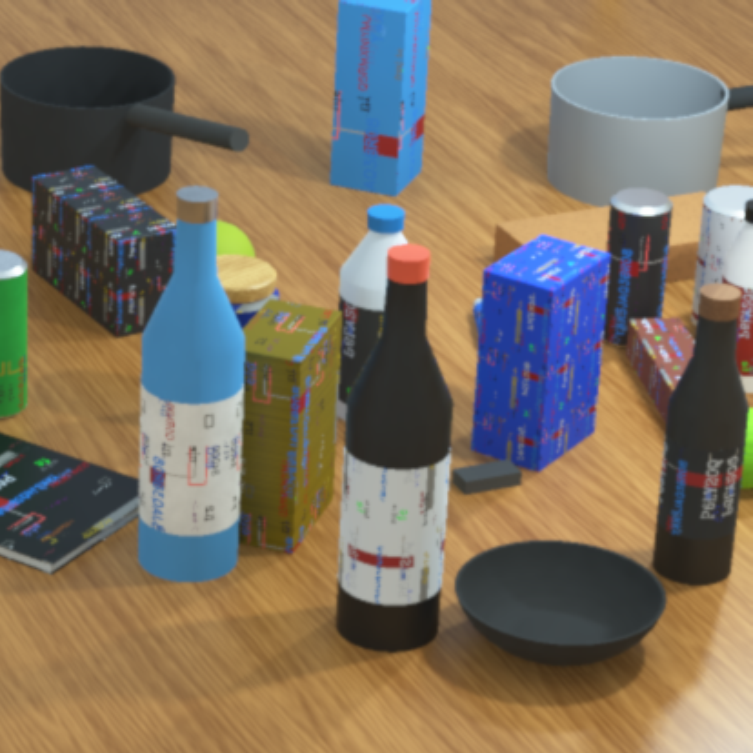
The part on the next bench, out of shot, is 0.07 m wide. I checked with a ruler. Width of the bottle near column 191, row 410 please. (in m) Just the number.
0.07
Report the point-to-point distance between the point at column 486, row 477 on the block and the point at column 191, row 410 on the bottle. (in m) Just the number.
0.31
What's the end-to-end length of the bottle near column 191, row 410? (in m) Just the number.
0.31
